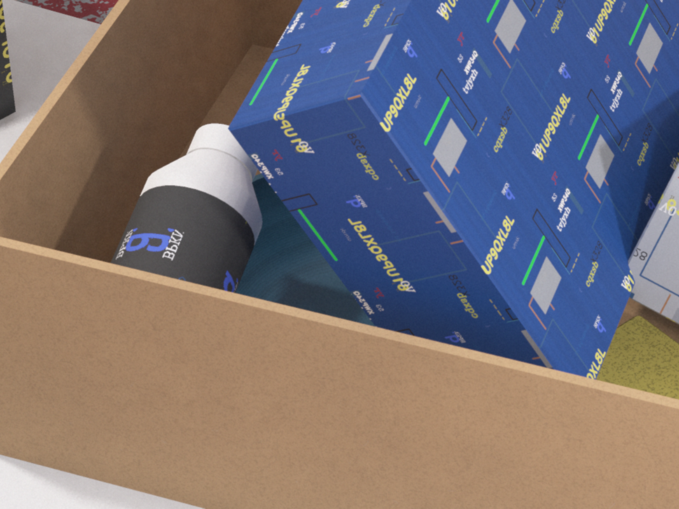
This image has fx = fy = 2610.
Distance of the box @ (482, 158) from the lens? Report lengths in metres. Around 0.966 m.
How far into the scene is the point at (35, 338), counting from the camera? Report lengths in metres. Around 1.033 m.
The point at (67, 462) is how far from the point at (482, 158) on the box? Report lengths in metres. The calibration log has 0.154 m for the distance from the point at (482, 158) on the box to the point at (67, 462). 0.154 m.
